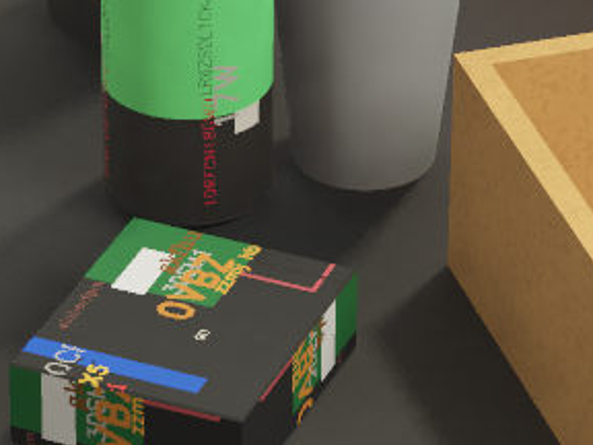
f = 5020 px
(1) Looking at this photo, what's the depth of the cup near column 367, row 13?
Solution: 1.54 m.
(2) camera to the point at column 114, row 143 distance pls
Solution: 1.55 m.
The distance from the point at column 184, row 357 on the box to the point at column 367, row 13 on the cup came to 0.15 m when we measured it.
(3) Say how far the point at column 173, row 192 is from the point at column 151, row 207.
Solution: 0.01 m.
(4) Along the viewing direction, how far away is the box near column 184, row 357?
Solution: 1.49 m.
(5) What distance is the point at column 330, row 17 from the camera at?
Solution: 1.58 m.
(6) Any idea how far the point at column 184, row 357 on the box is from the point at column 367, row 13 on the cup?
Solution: 0.15 m.
